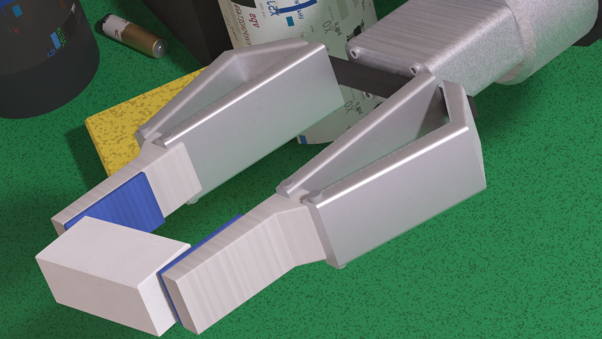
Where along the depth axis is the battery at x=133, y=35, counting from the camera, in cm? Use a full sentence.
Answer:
Along the camera's viewing axis, the battery at x=133, y=35 is 110 cm out.
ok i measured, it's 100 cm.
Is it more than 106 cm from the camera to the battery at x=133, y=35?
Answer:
No.
